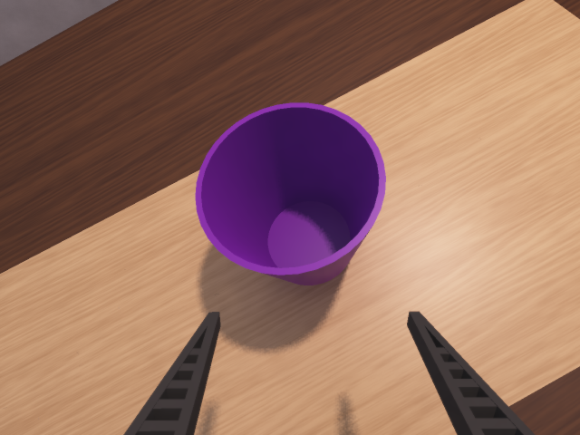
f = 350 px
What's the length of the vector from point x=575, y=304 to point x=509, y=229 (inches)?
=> 2.1 inches
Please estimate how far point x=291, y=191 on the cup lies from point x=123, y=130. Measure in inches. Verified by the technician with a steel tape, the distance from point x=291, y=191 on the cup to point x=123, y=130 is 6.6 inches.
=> 6.6 inches
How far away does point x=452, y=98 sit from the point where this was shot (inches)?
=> 9.9 inches
